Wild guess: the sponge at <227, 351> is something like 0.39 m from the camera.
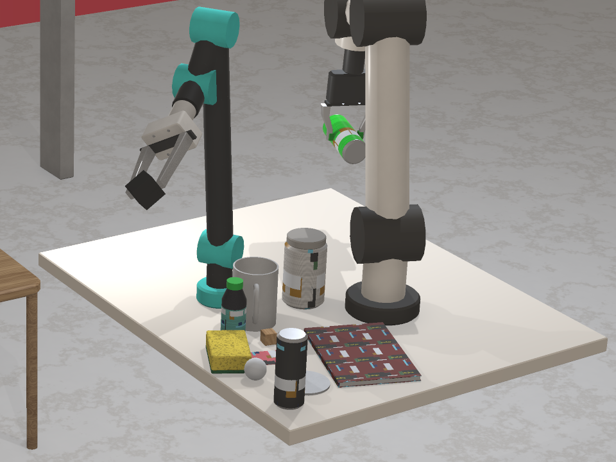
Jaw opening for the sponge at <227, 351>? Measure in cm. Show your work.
Distance from the camera ≈ 365.5 cm
Opposite edges: (206, 351), (249, 351)
Apparent span = 249 - 206 = 43 px
Focal length ≈ 2060 px
Real span = distance from the camera · apparent span / focal length = 365.5 · 43 / 2060 = 7.6 cm
